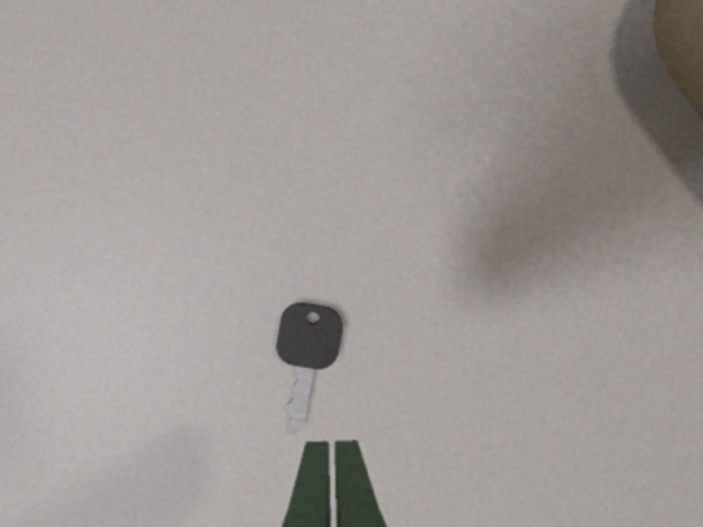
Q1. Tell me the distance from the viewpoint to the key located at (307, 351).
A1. 23.1cm.

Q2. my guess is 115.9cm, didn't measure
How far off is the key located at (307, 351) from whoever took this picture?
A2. 23.1cm.

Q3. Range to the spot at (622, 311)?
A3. 23.8cm.

